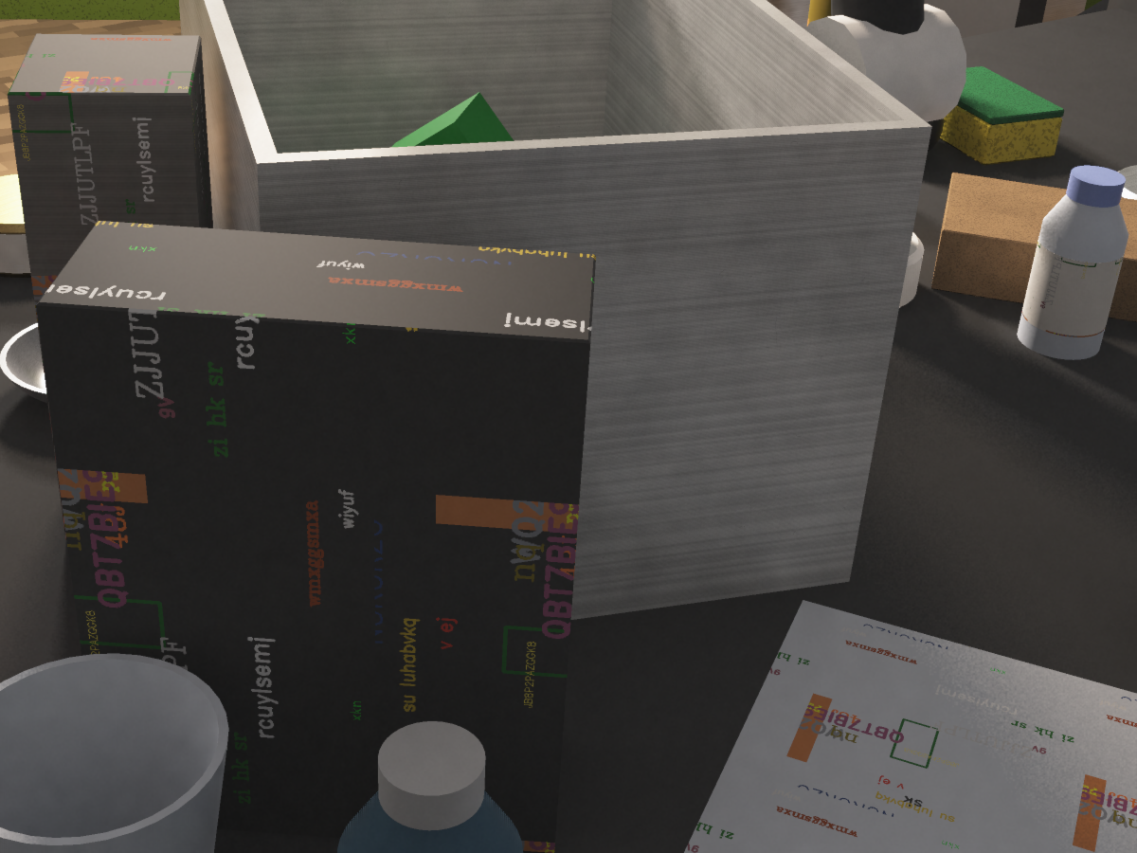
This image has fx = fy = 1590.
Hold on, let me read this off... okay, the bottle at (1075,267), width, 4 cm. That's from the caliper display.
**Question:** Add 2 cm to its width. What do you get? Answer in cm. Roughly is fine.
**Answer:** 6 cm

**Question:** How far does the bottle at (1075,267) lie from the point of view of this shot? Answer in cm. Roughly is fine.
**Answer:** 76 cm

